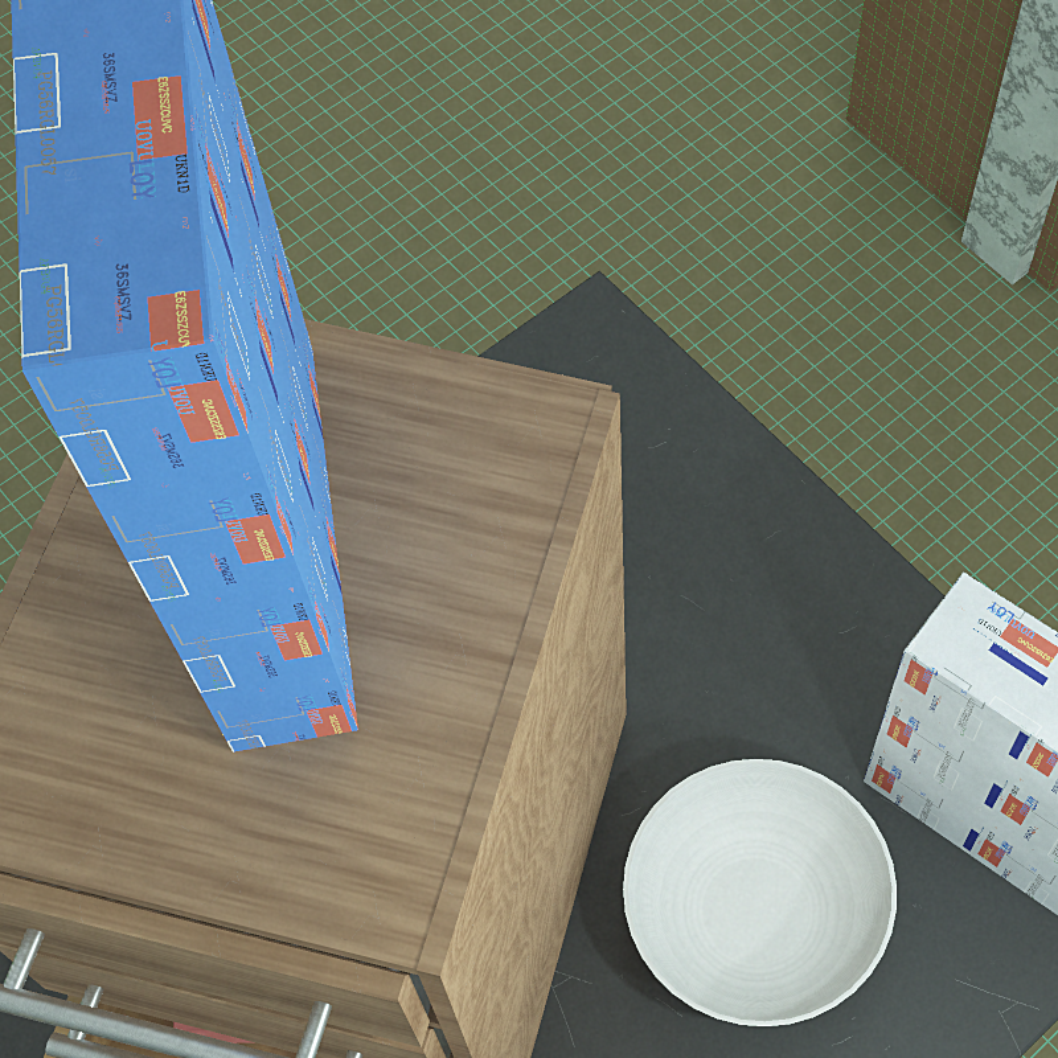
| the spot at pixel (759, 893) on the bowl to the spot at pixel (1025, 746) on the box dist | 23 centimetres |
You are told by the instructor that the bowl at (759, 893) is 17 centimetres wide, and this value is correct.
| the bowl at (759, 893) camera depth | 116 centimetres |
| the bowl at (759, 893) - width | 17 centimetres |
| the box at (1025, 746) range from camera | 101 centimetres |
